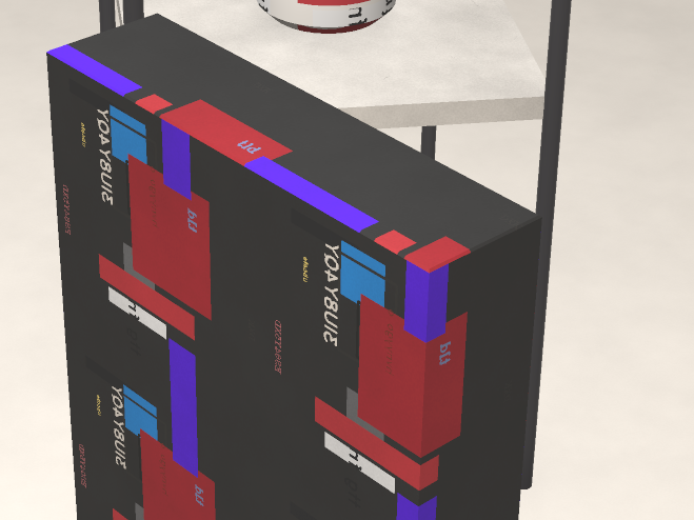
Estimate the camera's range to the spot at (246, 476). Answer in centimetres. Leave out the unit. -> 74
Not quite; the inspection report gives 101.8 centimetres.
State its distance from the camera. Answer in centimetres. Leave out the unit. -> 101.8
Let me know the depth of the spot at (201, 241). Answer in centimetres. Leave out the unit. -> 97.3
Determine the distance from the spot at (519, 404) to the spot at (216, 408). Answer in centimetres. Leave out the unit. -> 16.3
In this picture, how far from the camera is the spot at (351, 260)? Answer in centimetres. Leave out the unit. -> 88.9
